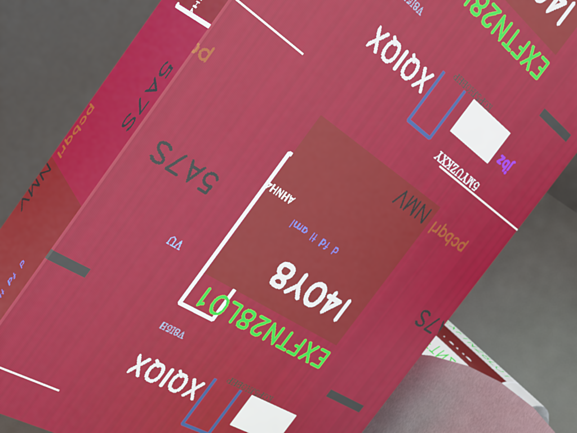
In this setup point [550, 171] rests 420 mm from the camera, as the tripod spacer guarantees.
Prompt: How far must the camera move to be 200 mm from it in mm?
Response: 220 mm

